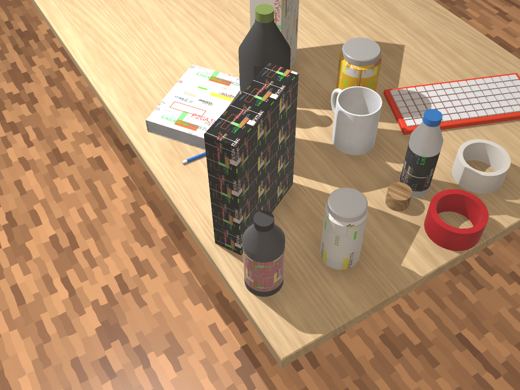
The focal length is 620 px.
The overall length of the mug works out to 131mm.
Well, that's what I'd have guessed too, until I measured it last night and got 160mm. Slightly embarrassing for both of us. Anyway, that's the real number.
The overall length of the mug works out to 160mm.
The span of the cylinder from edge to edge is 51mm.
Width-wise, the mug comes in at 100mm.
